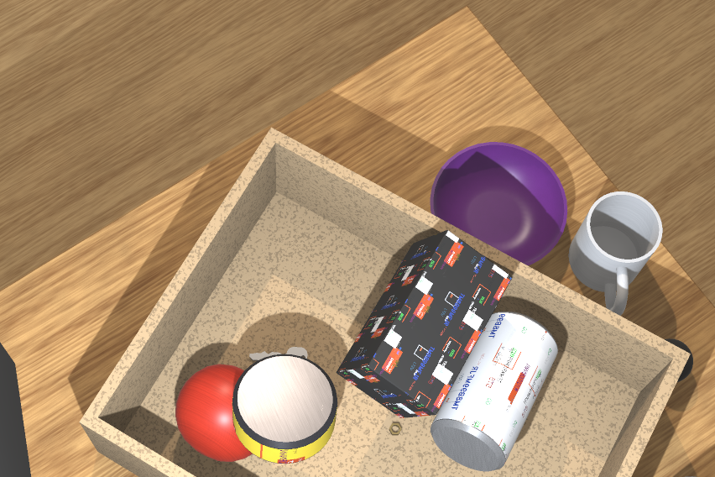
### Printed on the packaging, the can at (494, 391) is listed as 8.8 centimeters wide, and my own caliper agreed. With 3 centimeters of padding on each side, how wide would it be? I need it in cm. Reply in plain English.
That comes to 14.8 centimeters.

